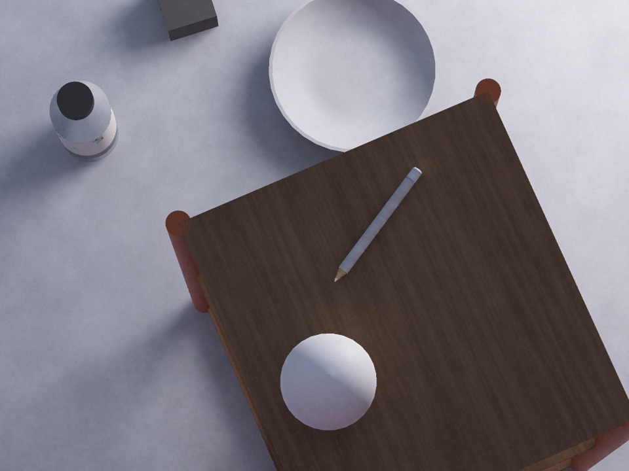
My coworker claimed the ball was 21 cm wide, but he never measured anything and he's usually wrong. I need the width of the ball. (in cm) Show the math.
Depth ≈ 181.6 cm
Edges: (280, 382), (376, 382)
Size in pixels = 376 − 280 = 96 px
Focal length ≈ 2650 px
Actual size = depth × size in pixels ÷ focal length = 181.6 × 96 ÷ 2650 = 6.6 cm
